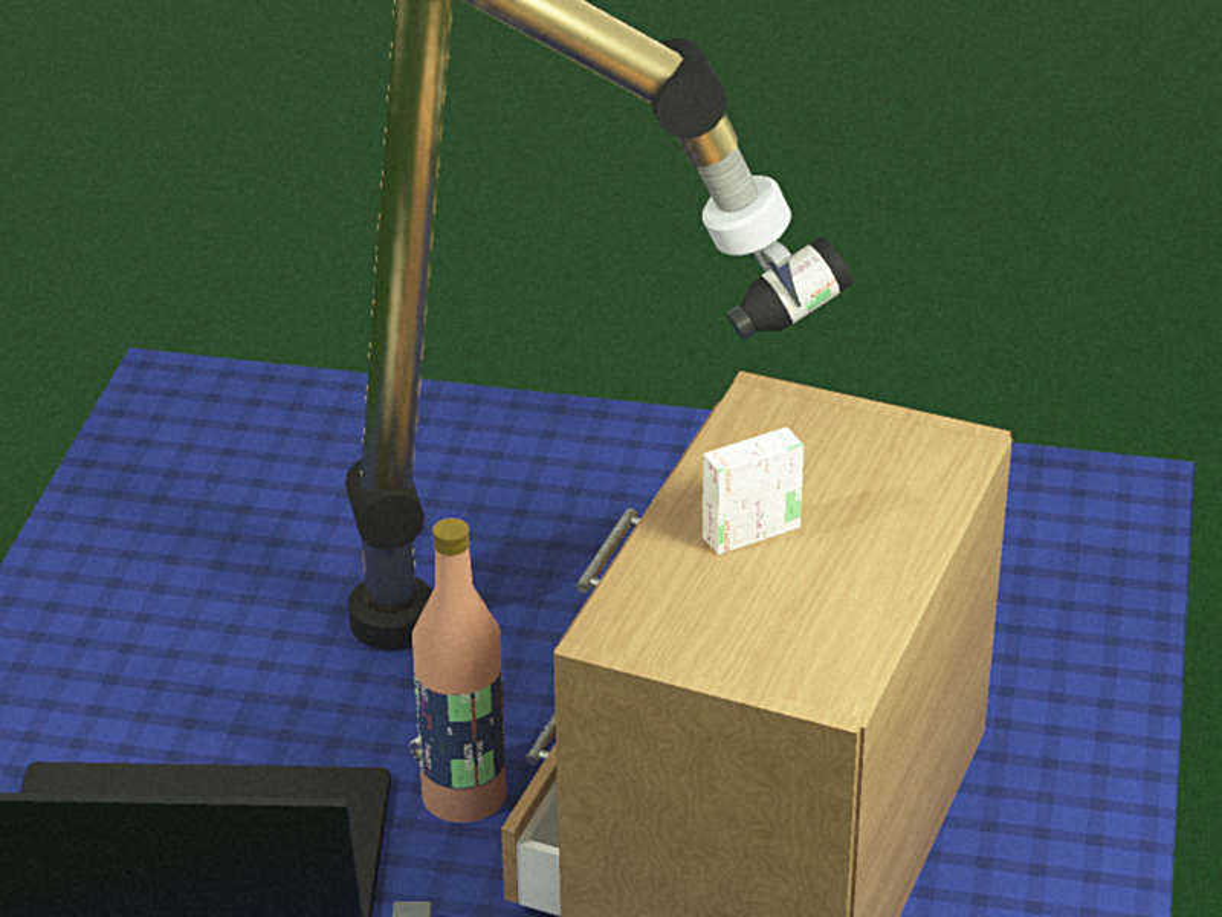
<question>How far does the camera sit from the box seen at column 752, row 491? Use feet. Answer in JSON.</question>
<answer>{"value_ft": 7.5}</answer>
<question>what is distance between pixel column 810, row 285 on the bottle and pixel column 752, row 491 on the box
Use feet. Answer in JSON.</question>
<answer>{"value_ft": 1.3}</answer>
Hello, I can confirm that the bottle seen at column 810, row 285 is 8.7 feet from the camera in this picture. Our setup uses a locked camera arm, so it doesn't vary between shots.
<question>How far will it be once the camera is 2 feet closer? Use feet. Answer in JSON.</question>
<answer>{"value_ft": 6.7}</answer>
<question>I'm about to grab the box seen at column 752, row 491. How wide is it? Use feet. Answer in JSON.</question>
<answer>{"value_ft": 0.3}</answer>
